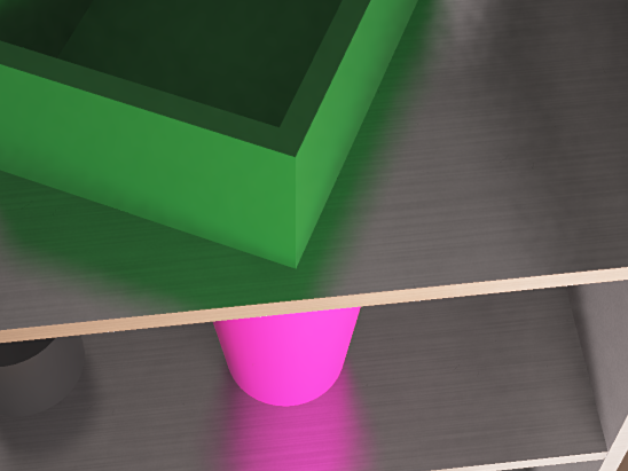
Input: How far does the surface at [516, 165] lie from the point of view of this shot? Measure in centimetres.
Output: 41cm
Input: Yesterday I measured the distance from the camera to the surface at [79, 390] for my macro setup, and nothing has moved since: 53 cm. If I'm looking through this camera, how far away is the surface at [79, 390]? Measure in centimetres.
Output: 53cm
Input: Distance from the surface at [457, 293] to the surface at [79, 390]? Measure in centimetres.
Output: 20.1cm
